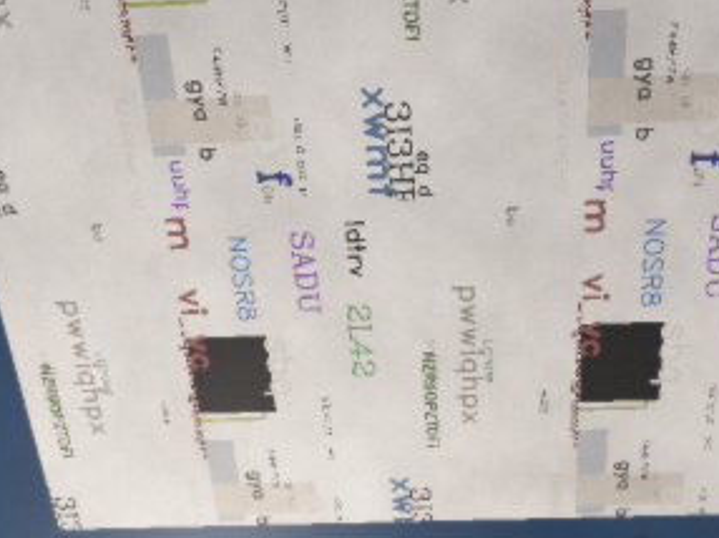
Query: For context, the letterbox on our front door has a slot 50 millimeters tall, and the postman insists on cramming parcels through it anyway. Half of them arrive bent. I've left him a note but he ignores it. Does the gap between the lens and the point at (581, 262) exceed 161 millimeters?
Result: Yes
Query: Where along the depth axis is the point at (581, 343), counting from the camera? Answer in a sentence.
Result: I'd say 207 millimeters.
